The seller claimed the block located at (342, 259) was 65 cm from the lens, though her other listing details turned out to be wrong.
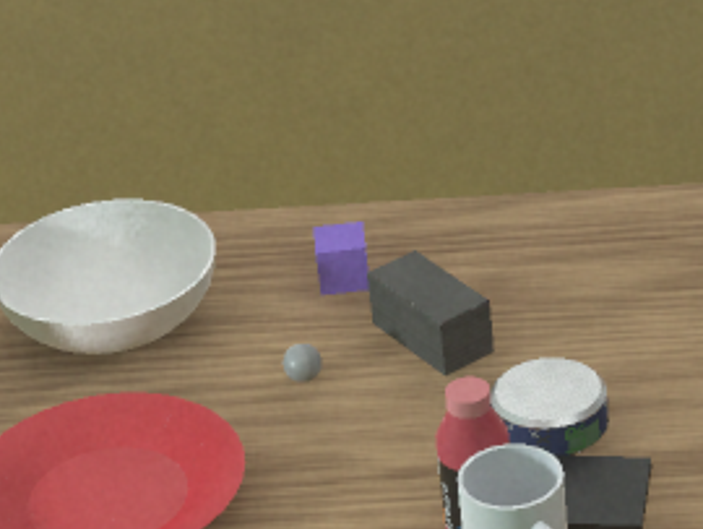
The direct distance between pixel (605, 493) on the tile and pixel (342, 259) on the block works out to 35 cm.
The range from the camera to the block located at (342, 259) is 207 cm.
